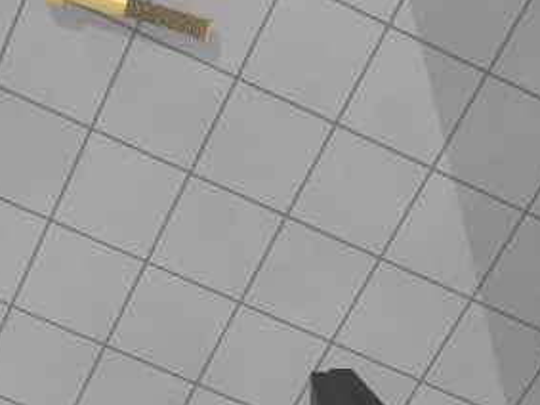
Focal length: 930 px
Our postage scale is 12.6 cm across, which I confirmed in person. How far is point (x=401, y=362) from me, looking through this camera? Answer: About 24.8 cm.
